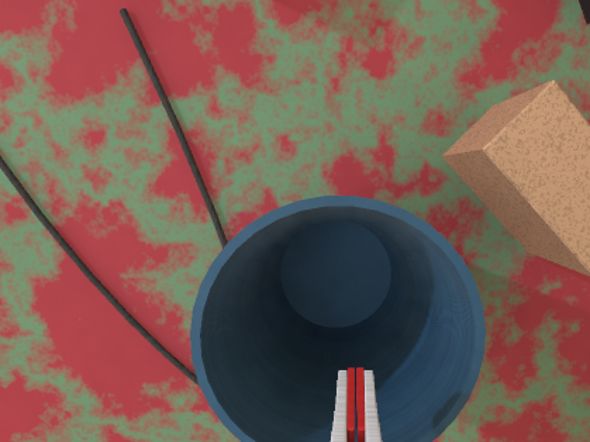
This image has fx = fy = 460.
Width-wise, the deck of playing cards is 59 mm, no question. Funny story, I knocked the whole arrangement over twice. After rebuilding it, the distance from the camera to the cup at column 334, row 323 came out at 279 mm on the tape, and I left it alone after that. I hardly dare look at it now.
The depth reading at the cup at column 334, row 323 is 279 mm.
